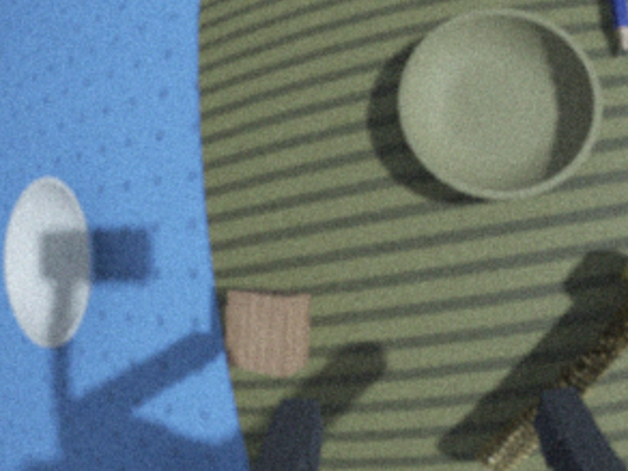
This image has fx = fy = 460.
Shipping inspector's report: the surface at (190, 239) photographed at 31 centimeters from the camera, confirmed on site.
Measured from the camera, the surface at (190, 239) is 31 centimeters away.
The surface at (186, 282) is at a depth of 31 centimeters.
